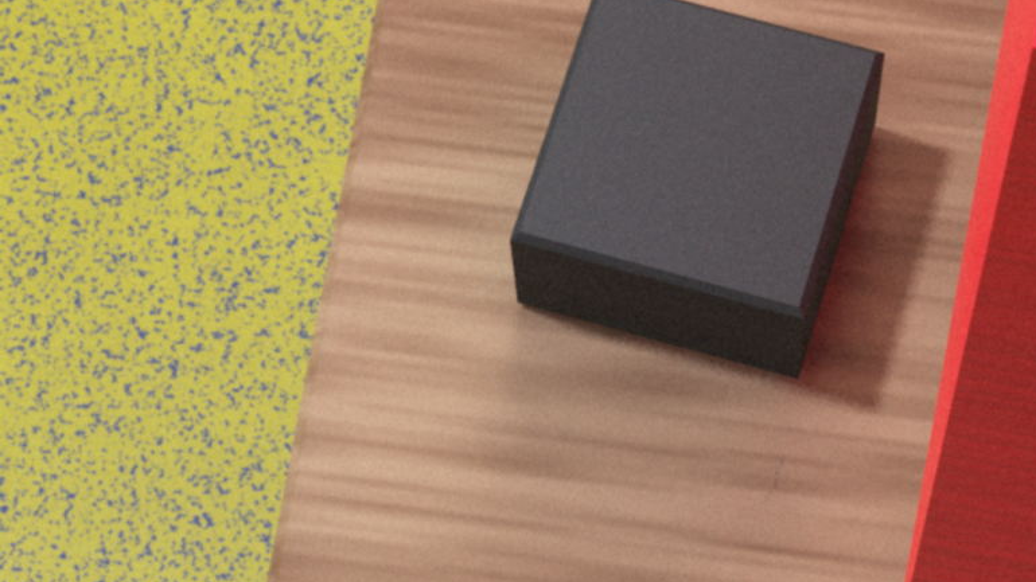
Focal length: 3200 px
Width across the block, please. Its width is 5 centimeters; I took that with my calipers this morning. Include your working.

Actual span = 5.0 cm (given)
There's nothing to calculate: the width is 5.0 cm.
